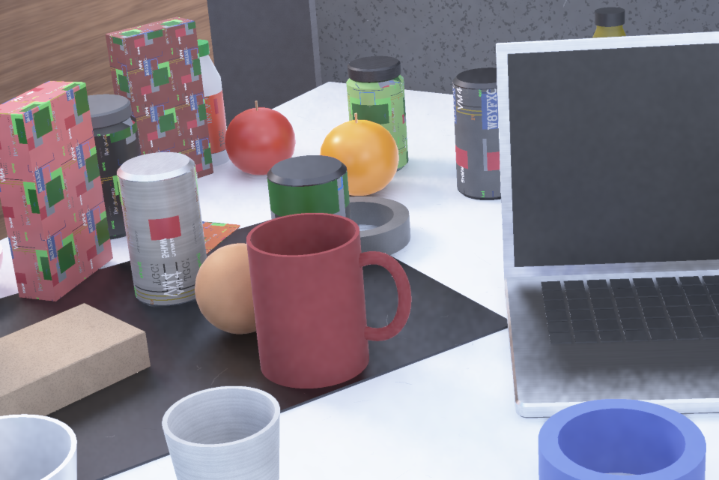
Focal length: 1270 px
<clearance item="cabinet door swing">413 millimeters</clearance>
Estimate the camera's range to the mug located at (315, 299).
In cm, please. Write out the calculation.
Real size ≈ 11.7 cm
Endpoints: (254, 306), (410, 289)
Size in pixels = √((410 - 254)² + (306 - 289)²) = 157 px
Distance from the camera = focal length · real size / size in pixels = 1270 · 11.7 / 157 = 94.6 cm
